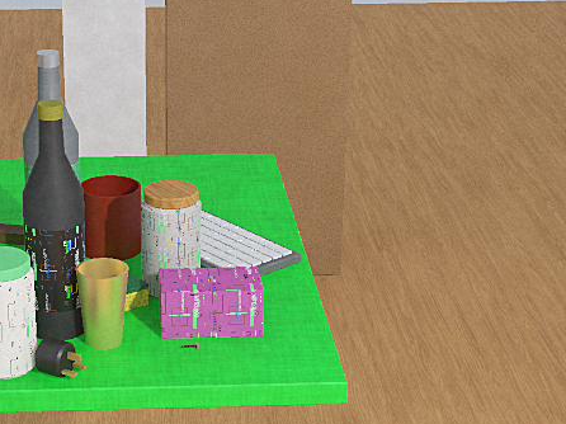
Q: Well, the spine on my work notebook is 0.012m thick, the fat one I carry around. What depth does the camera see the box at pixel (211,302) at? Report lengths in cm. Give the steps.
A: Actual size: about 9.1 cm
Edge pixels: (210, 268), (212, 337)
Apparent size = sqrt((212 - 210)^2 + (337 - 268)^2) = 69 px
Focal length: about 1580 px
Depth = focal length * actual size / apparent size = 1580 * 9.1 / 69 = 208.4 cm
